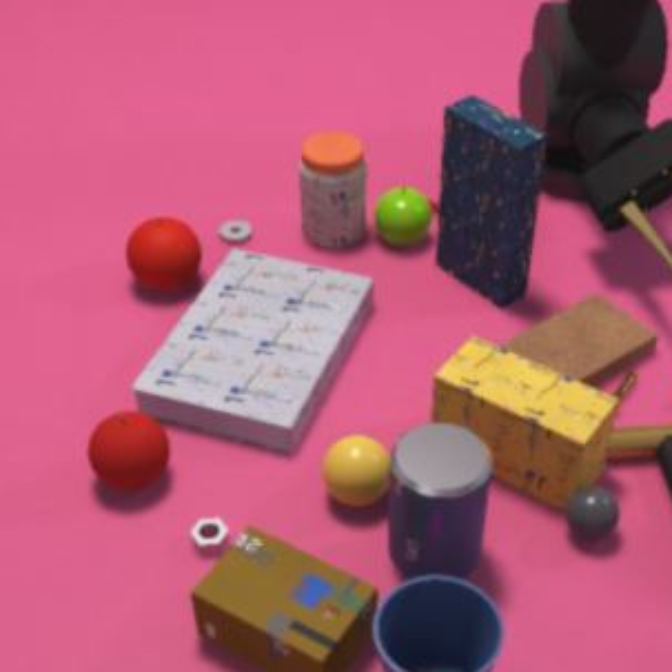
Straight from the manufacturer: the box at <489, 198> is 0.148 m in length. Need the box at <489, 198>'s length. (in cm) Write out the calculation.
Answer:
Actual size = 14.8 cm (as stated)
Answer: 14.8 cm
